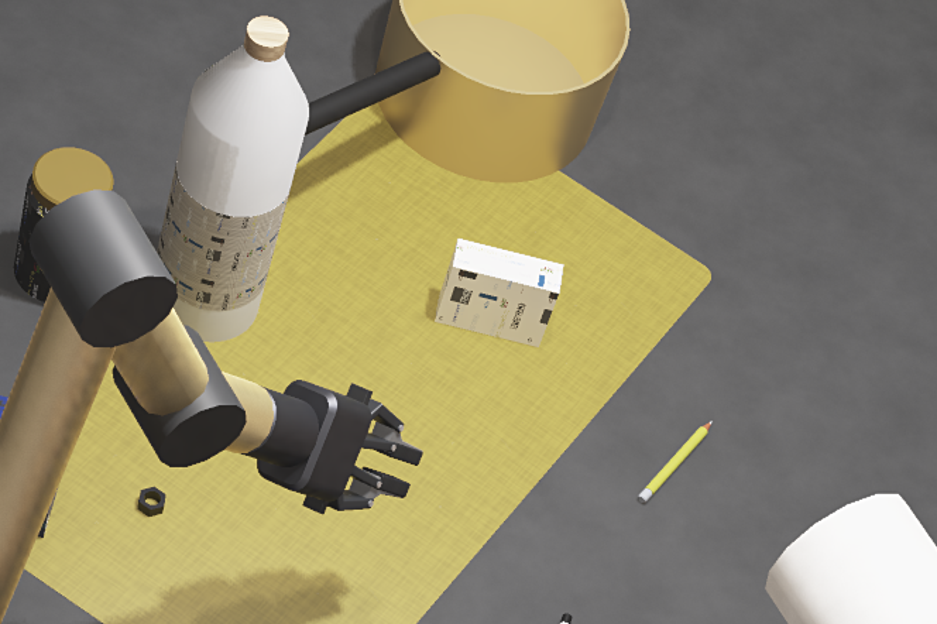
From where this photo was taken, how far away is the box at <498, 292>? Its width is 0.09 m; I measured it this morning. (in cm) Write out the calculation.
Actual size ≈ 9.0 cm (from the question)
Edges: (444, 279), (554, 306)
Apparent size = √((554 - 444)² + (306 - 279)²) = 113 px
Focal length ≈ 3140 px
Distance = focal length × actual size / apparent size = 3140 × 9.0 / 113 = 250.1 cm
